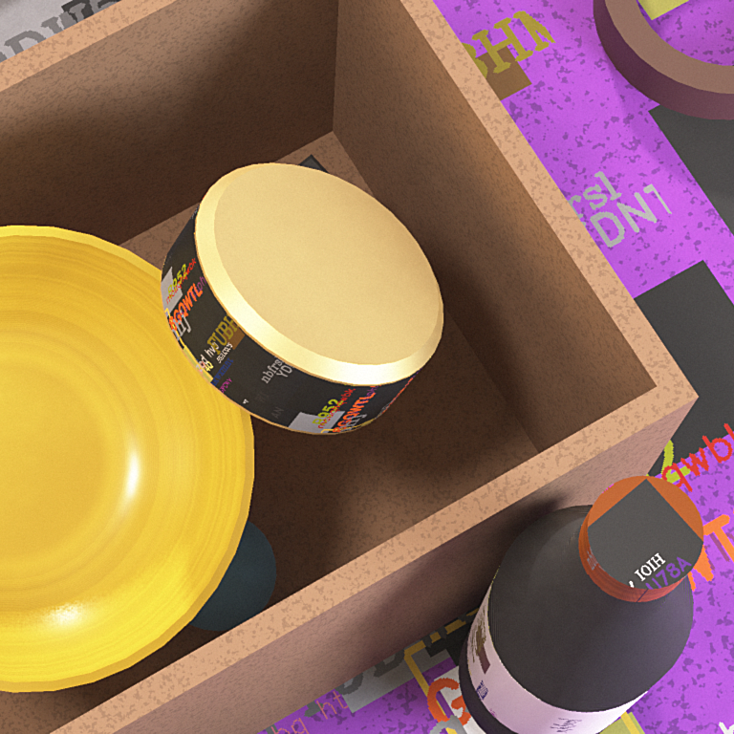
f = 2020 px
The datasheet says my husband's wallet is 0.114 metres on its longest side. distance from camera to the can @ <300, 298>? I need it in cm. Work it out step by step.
Real size ≈ 8.3 cm
Endpoints: (194, 211), (406, 385)
Size in pixels = √((406 − 194)² + (385 − 211)²) = 274 px
Distance = focal length × real size ÷ size in pixels = 2020 × 8.3 ÷ 274 = 61.2 cm
